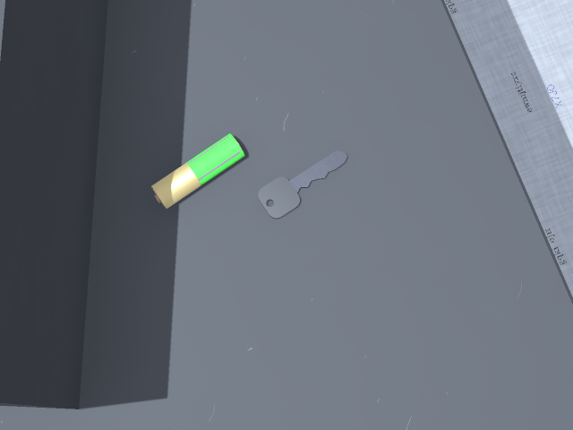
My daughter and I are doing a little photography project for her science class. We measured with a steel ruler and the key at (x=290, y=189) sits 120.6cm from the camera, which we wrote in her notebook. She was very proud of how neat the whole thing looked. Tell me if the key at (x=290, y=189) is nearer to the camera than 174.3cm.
Yep.
